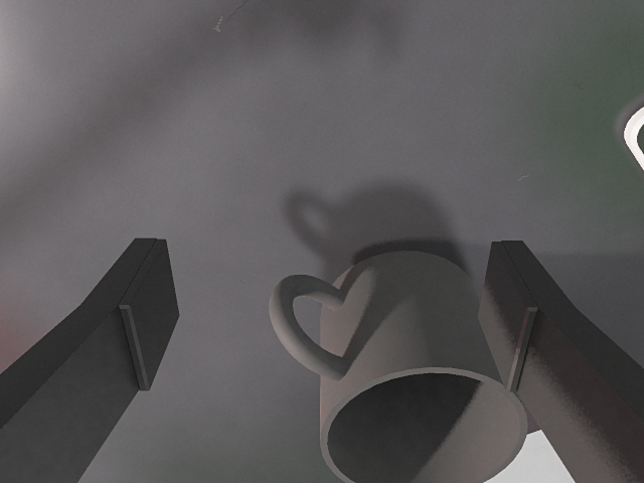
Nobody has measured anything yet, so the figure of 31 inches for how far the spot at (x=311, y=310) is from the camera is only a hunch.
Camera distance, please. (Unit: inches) 11 inches
